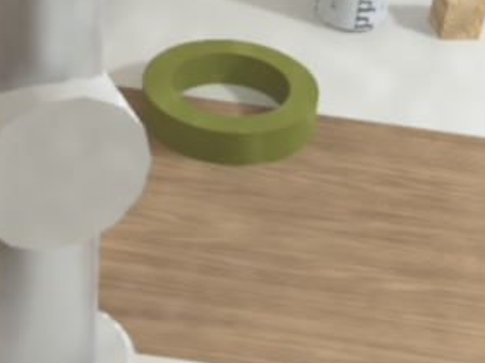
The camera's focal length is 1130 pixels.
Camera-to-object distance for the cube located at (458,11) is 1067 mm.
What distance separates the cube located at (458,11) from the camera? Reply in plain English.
You said it's 1067 mm.

